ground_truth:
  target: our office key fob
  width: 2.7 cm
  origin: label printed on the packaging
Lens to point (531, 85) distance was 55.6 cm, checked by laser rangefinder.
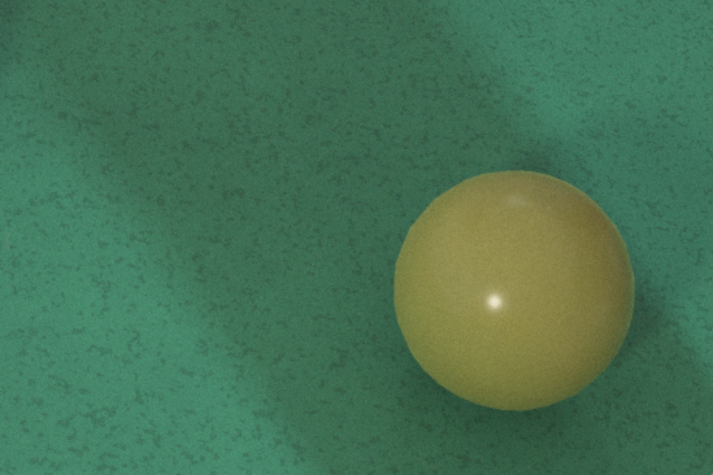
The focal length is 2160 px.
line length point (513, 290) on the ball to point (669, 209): 10.3 cm
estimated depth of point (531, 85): 55.6 cm
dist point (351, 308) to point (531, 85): 9.6 cm
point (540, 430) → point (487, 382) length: 3.2 cm
